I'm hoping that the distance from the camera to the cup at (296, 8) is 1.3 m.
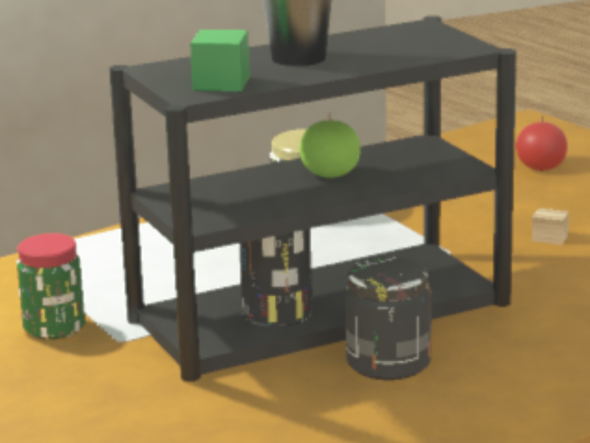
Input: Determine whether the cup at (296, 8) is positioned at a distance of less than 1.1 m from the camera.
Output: no
